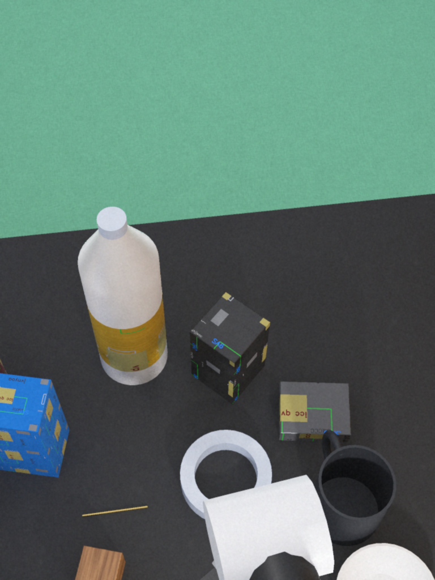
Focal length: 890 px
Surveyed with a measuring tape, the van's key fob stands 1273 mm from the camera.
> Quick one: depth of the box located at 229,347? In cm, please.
104.2
